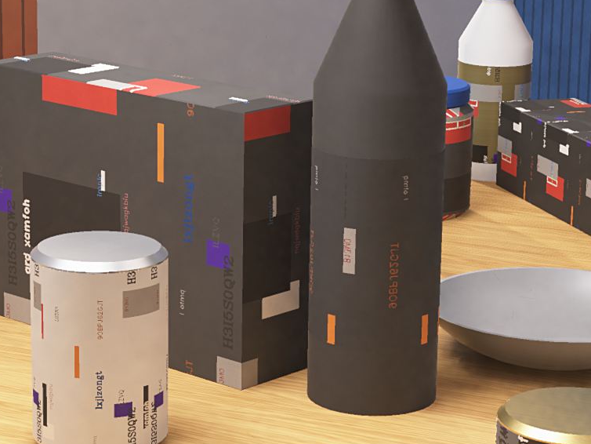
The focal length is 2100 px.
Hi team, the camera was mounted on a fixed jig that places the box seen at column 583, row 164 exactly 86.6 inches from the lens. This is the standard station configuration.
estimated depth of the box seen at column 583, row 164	86.6 inches.
